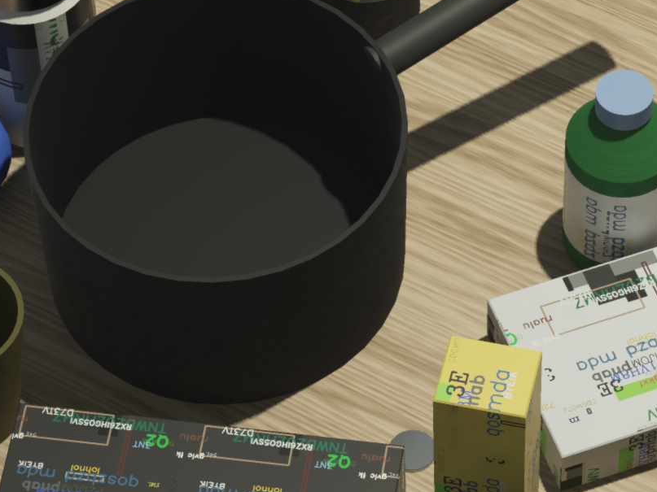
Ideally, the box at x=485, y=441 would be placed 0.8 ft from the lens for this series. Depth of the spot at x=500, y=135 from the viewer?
The distance between the lens and the spot at x=500, y=135 is 6.9 ft.
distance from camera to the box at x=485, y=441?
The box at x=485, y=441 has a depth from the camera of 5.9 ft.
